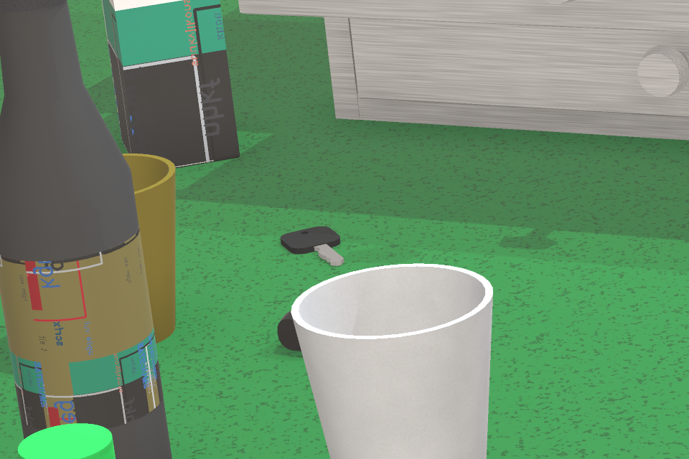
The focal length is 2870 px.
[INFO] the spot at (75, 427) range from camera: 91.5 cm
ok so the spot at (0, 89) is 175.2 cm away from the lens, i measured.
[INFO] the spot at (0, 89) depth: 175.2 cm
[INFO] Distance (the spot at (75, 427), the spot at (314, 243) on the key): 53.6 cm
